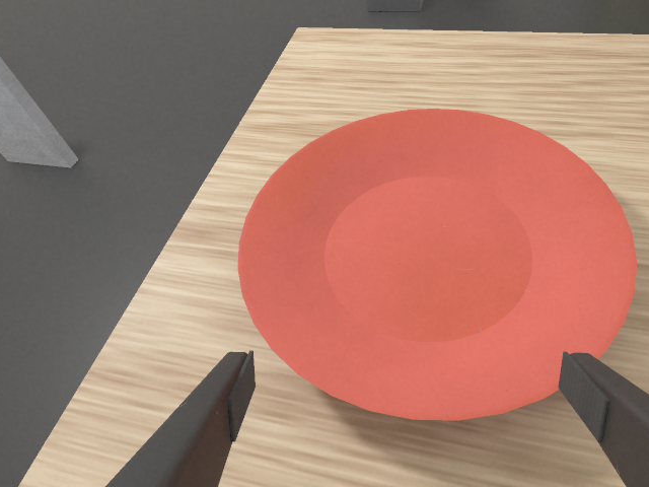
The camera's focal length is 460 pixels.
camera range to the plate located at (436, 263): 253 mm.
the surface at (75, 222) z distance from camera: 1284 mm.
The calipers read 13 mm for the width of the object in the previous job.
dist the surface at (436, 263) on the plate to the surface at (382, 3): 1762 mm.
